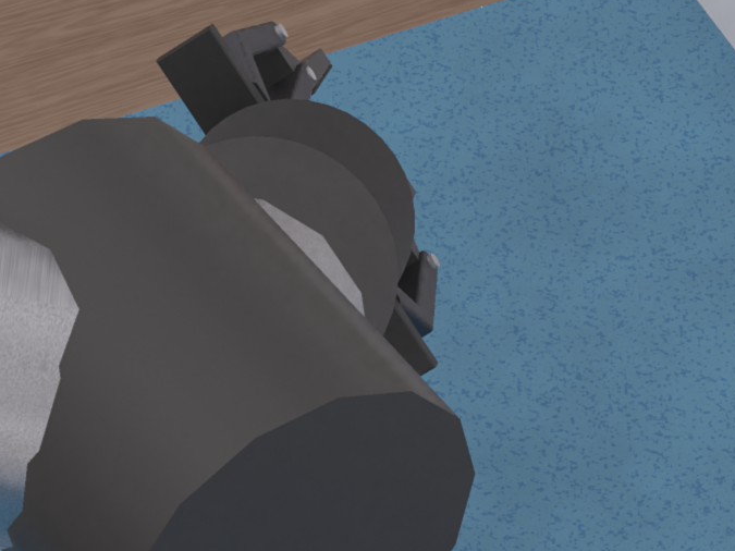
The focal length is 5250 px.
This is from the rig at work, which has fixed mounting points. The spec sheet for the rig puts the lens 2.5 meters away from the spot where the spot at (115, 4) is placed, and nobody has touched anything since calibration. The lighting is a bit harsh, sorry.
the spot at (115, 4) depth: 2.5 meters
